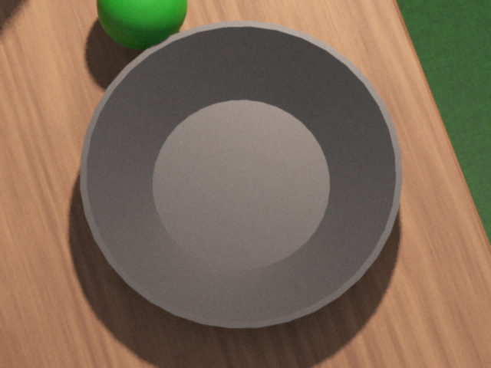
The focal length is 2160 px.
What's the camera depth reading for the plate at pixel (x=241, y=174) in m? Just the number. 1.009
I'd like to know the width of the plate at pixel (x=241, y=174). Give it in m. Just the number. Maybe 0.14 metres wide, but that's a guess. 0.147
